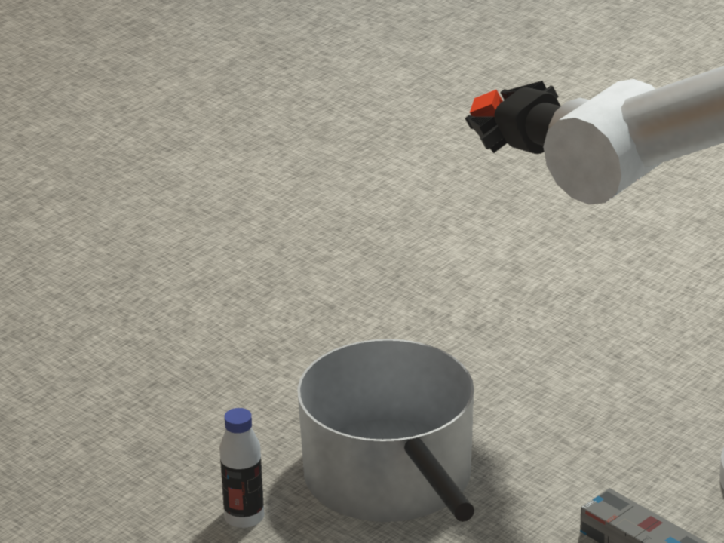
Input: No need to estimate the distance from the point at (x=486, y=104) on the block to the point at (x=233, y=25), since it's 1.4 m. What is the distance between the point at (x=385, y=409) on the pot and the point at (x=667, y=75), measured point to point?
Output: 1.27 m
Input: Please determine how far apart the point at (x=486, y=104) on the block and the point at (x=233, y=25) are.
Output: 1.4 m
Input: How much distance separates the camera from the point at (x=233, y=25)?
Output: 4.75 m
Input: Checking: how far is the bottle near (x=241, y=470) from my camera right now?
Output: 3.3 m
